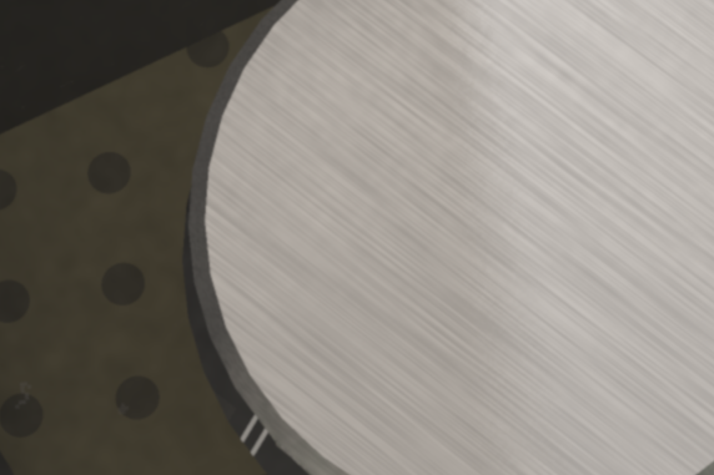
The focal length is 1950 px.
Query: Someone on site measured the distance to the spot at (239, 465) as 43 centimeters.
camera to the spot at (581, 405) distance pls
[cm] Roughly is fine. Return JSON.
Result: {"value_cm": 24}
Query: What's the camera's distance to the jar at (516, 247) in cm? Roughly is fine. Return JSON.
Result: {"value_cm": 25}
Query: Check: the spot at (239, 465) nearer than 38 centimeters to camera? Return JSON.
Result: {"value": false}
